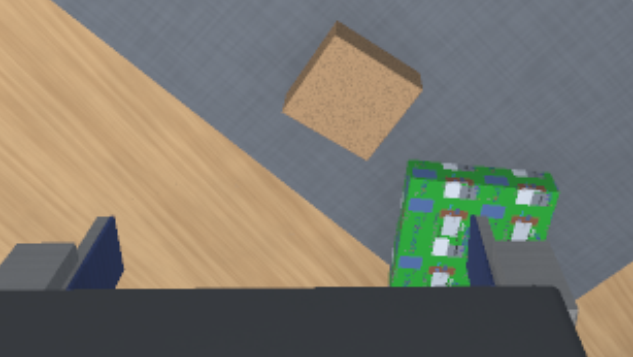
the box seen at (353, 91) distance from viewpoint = 474 mm
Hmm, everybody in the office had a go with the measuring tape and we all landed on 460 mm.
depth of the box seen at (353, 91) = 460 mm
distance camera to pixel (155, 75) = 499 mm
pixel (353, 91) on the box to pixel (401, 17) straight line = 66 mm
